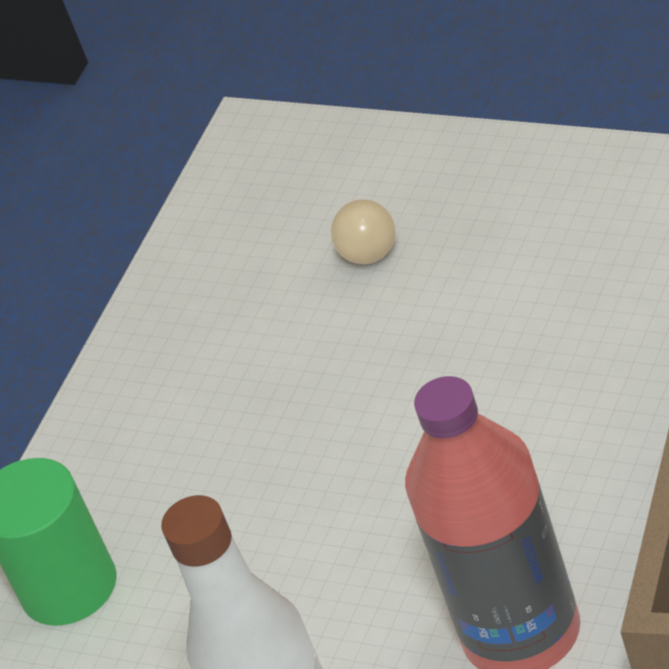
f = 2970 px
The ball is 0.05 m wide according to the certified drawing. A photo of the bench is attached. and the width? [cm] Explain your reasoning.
Physical size = 5.0 cm (given)
Answer: 5.0 cm
